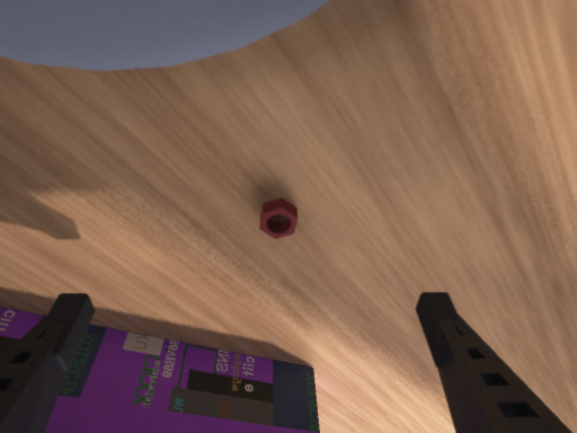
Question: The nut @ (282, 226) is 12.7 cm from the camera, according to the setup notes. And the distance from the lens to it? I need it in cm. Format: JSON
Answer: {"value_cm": 12.7}

